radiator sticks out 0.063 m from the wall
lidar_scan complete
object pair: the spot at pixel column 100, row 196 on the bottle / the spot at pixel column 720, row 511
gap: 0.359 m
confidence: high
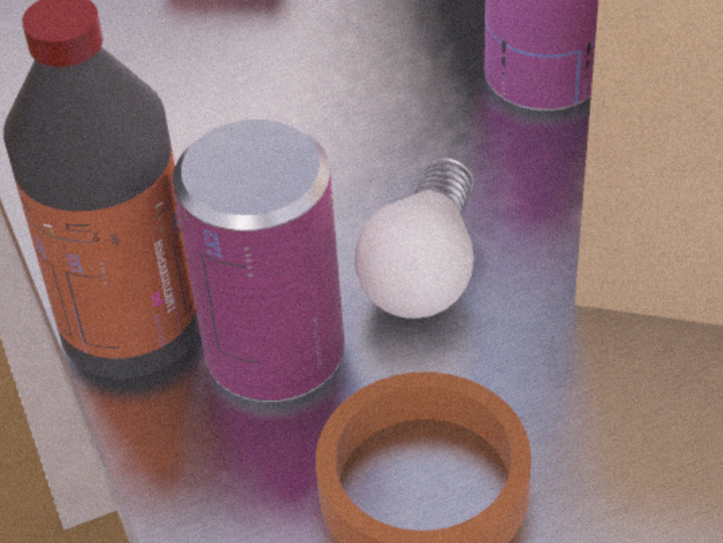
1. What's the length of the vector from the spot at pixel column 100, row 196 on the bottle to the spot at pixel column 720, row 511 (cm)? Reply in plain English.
I'll go with the given 35.9 centimeters.
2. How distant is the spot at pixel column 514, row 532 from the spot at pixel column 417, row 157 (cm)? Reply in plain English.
29 centimeters
